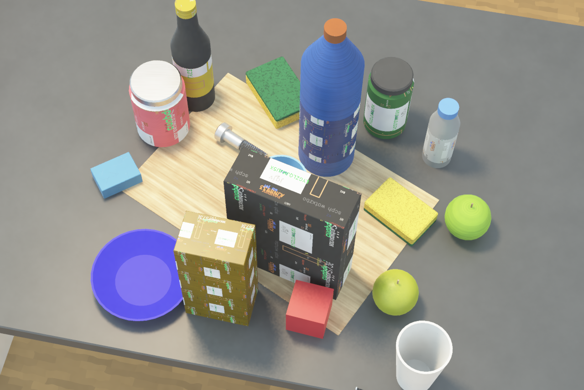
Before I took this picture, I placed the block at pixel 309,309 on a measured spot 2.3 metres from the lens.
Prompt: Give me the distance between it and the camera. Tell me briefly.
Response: It's 2.3 metres away.

